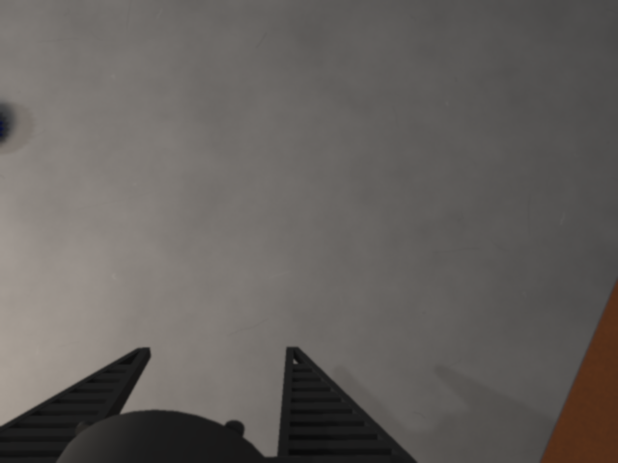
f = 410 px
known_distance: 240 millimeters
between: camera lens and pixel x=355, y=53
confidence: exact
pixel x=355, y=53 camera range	240 millimeters
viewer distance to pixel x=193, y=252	220 millimeters
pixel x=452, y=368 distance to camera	210 millimeters
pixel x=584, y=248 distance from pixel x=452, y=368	97 millimeters
